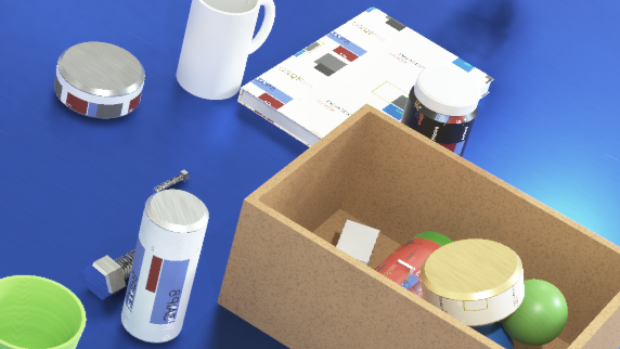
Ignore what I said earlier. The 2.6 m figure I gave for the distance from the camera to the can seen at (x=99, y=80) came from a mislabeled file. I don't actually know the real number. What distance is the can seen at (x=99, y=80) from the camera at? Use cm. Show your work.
True span: about 8.1 cm
Edges: (57, 72), (141, 88)
Apparent span = sqrt((141 - 57)^2 + (88 - 72)^2) = 86 px
Focal length: about 2020 px
Depth = focal length * true span / apparent span = 2020 * 8.1 / 86 = 190.3 cm
